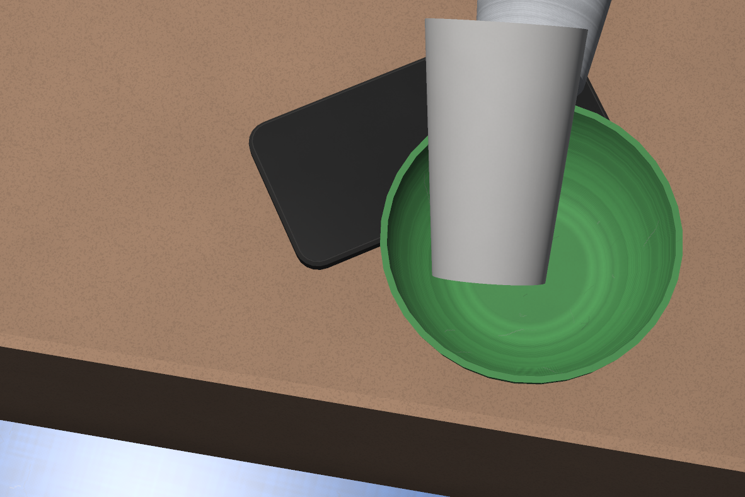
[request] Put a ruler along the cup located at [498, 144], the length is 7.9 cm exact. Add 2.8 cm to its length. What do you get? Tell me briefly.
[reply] It works out to 10.7 cm.
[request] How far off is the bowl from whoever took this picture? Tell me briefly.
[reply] Measured from the camera, the bowl is 74.5 cm away.
